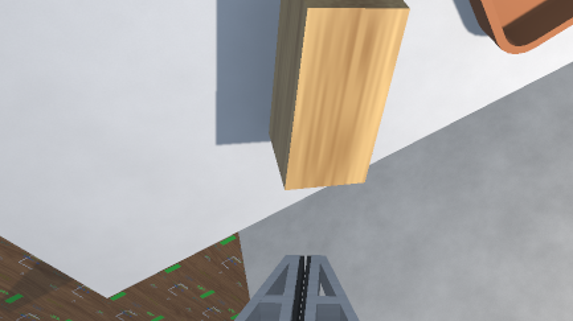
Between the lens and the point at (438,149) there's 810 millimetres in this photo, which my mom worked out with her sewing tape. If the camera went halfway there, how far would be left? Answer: It works out to 405 millimetres.
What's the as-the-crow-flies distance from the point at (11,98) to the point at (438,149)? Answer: I get 643 millimetres.
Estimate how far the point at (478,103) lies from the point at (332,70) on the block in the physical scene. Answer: Straight line: 180 millimetres.
